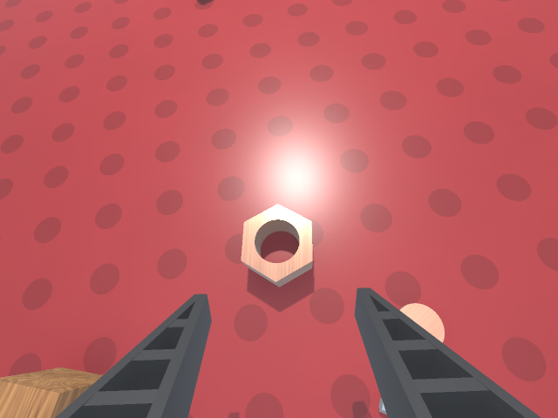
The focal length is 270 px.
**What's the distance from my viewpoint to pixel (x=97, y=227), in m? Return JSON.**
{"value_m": 0.186}

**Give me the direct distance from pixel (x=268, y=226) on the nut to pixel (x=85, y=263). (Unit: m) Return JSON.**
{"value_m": 0.124}

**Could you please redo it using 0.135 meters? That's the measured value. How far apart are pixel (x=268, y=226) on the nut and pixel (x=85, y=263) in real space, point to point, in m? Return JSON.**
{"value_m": 0.135}

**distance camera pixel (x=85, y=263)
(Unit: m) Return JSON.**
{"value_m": 0.193}

